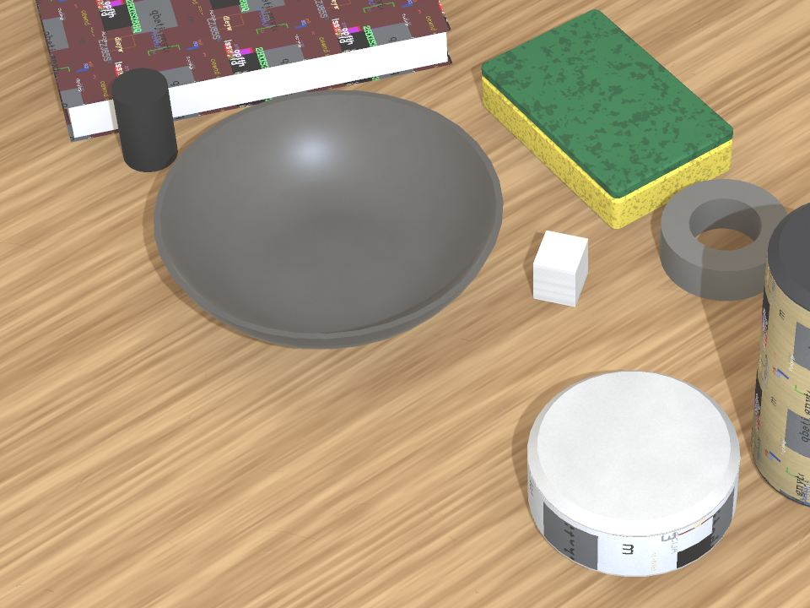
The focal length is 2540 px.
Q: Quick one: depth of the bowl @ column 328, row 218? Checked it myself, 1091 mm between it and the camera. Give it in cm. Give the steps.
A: Depth = 109.1 cm (your figure)
So the depth is 109.1 cm.
